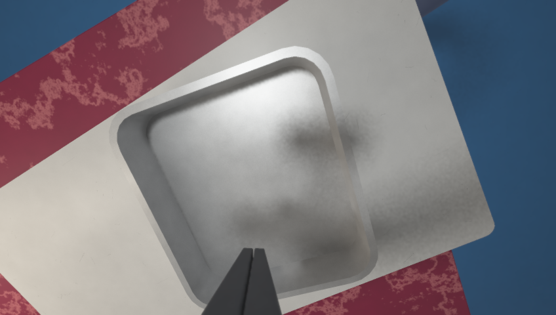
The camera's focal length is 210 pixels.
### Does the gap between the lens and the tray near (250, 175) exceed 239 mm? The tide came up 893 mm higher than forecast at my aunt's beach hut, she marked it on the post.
no

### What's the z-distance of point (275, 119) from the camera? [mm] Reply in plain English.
Roughly 191 mm.

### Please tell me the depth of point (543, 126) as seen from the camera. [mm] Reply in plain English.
I'd estimate 880 mm.

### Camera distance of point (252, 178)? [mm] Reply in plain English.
About 206 mm.

